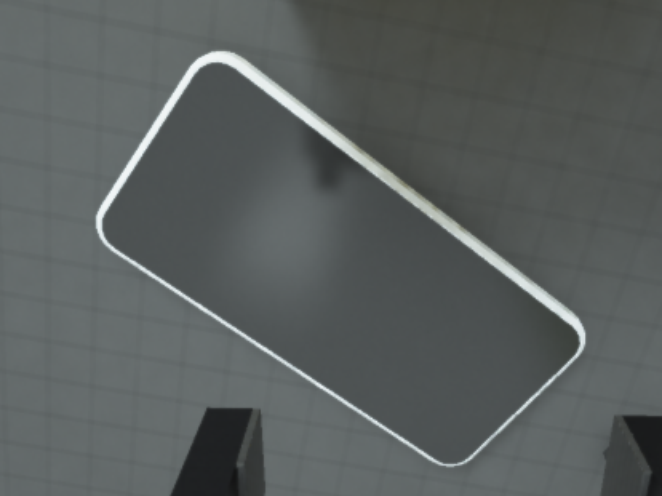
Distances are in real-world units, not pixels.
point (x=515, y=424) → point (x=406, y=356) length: 5 centimetres
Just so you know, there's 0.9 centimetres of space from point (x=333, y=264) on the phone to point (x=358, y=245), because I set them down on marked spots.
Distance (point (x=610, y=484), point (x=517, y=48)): 11.1 centimetres
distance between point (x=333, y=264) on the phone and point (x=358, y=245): 0.9 centimetres
